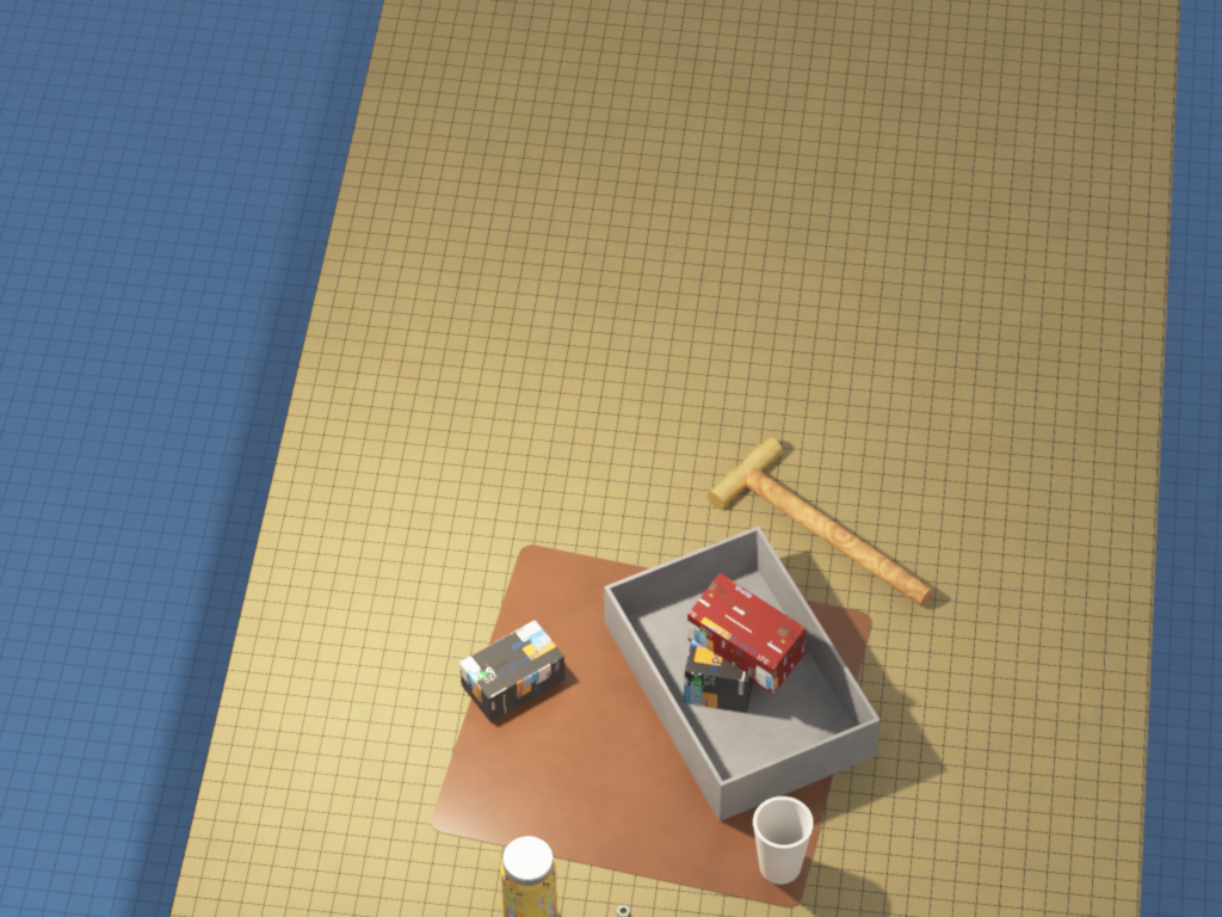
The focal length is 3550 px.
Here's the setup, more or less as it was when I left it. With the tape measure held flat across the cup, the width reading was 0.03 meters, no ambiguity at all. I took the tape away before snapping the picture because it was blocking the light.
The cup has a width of 0.03 meters.
